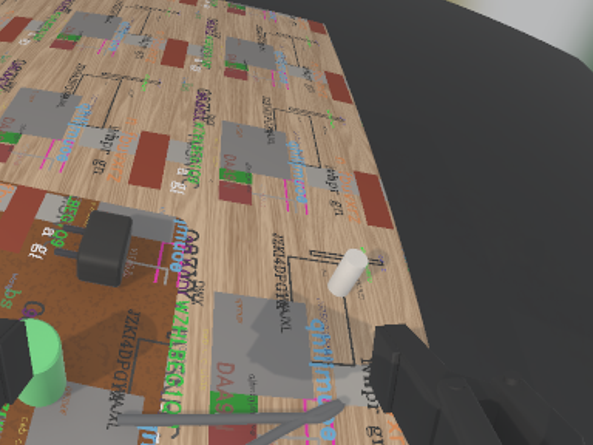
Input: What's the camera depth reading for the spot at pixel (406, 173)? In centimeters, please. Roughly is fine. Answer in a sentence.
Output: The camera is separated from the spot at pixel (406, 173) by 186cm.
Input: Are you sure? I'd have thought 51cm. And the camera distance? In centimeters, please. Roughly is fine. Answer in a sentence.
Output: Relative to the camera, the spot at pixel (406, 173) sits at a depth of 186cm.
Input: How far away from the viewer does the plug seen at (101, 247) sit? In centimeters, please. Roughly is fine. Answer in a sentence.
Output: The distance between the lens and the plug seen at (101, 247) is 25cm.
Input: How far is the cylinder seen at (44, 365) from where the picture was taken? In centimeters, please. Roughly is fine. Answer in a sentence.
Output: The z-distance from the camera to the cylinder seen at (44, 365) is 18cm.
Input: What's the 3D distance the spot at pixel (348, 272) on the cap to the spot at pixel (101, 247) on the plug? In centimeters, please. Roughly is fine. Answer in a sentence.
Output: The segment joining the spot at pixel (348, 272) on the cap and the spot at pixel (101, 247) on the plug has a length of 15cm.
